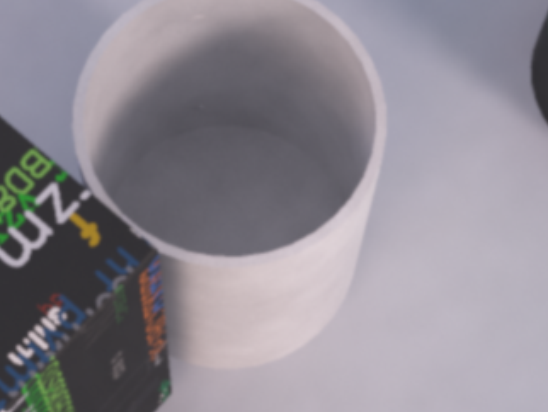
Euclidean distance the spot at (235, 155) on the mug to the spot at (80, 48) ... 7 centimeters.
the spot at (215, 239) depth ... 60.2 centimeters.
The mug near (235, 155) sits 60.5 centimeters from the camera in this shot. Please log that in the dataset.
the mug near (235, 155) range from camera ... 60.5 centimeters.
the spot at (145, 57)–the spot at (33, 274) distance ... 12 centimeters.
